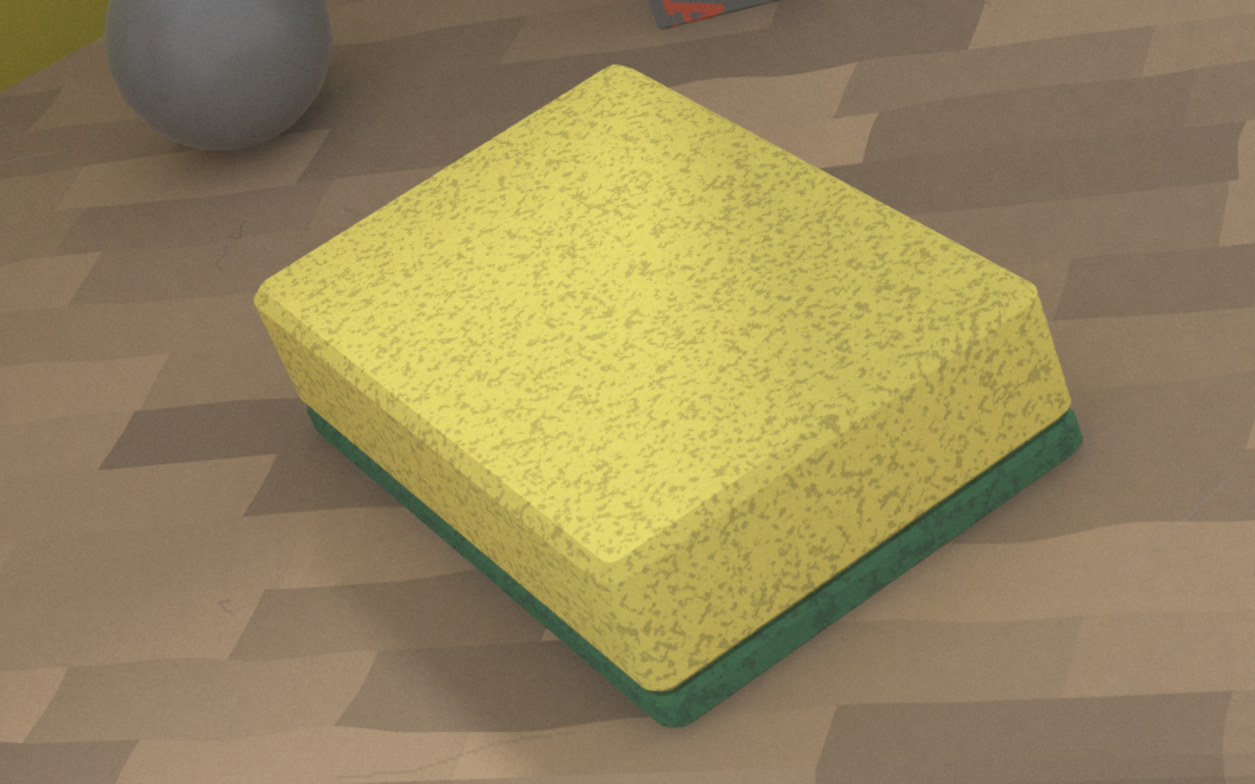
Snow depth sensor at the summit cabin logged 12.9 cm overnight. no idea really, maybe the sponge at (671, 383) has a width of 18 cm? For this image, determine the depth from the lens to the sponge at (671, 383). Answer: About 42.9 cm from the camera.
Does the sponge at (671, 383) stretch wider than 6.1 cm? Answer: yes
